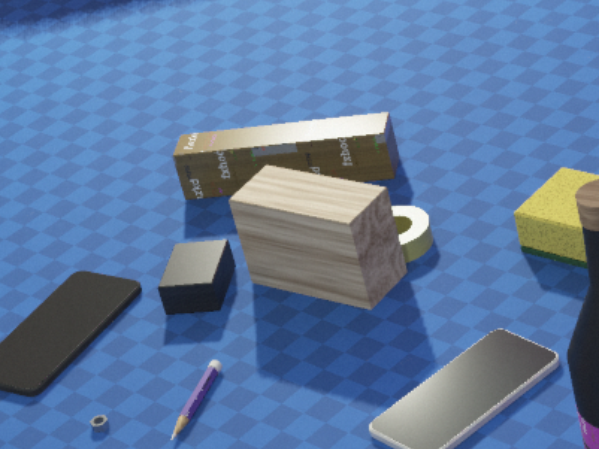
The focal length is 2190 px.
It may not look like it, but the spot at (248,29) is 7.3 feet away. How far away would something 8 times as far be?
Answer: 58.4 feet.
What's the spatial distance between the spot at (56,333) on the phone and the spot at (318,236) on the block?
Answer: Approx. 0.8 feet.
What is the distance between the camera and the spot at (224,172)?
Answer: Approx. 6.4 feet.
